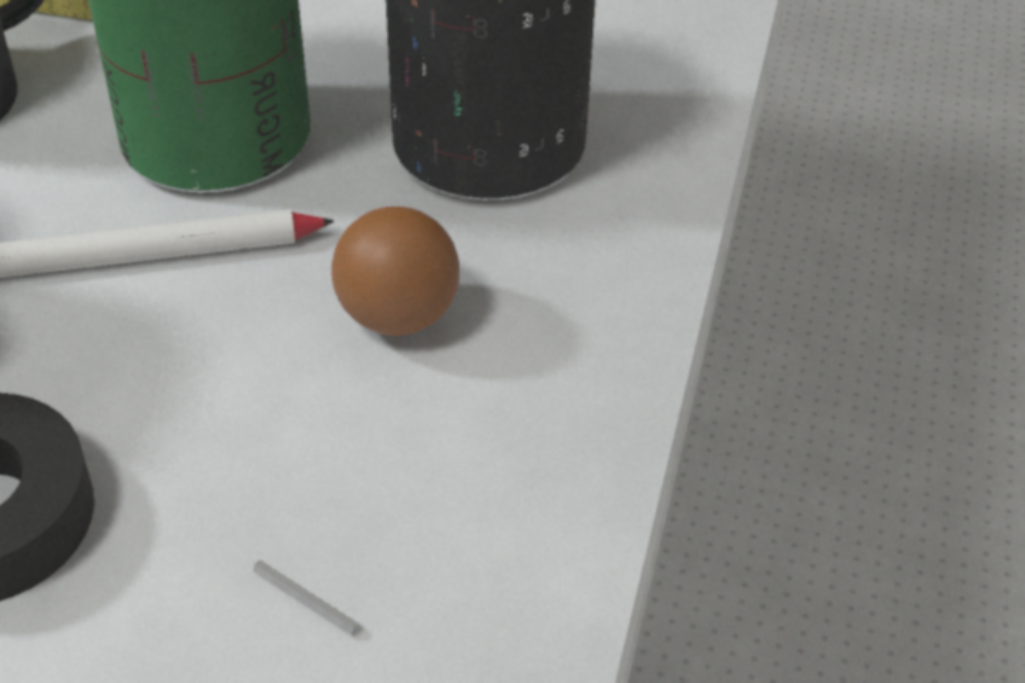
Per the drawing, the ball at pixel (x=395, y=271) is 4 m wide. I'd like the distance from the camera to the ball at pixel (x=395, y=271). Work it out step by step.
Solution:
4 m can't be right, so I'll go by the picture.
Real size ≈ 4.1 cm
Endpoints: (330, 271), (459, 271)
Apparent size = 459 − 330 = 129 px
Focal length ≈ 1490 px
Depth = focal length × real size / apparent size = 1490 × 4.1 / 129 = 47.4 cm
